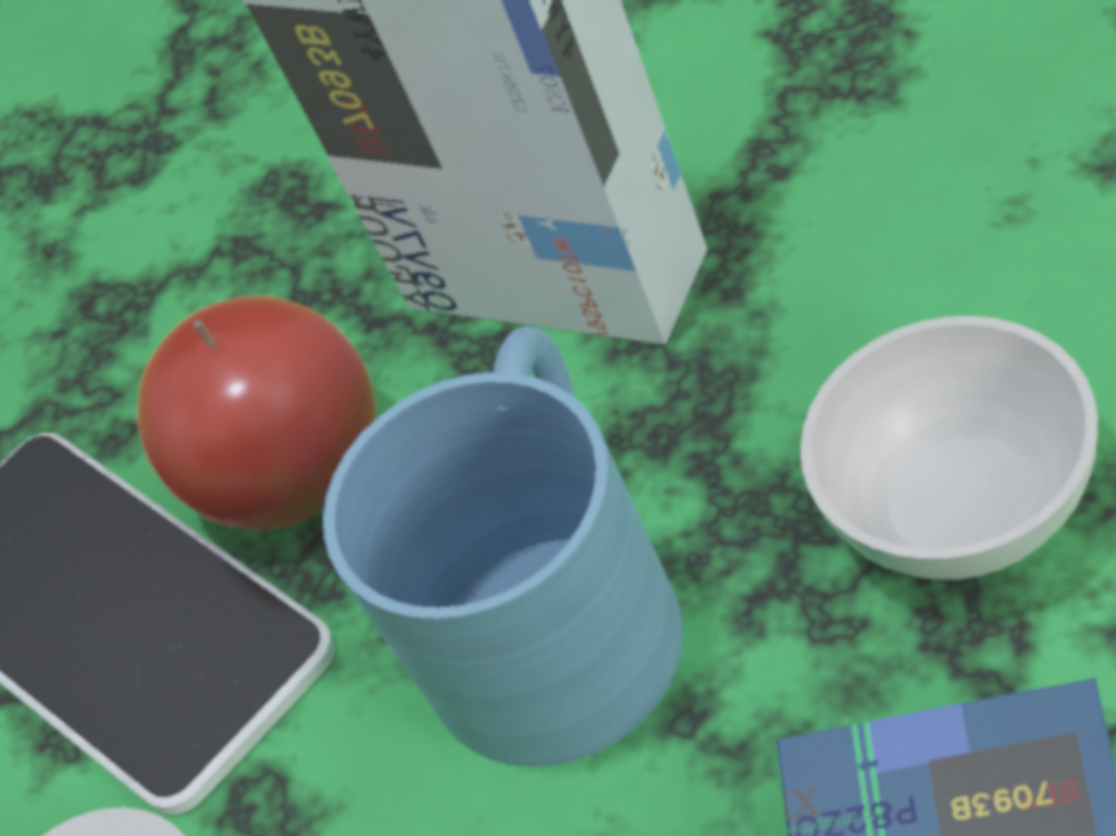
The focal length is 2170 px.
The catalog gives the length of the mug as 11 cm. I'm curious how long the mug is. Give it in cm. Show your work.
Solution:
Actual size = 11.0 cm (from the question)
There's nothing to calculate: the length is 11.0 cm.
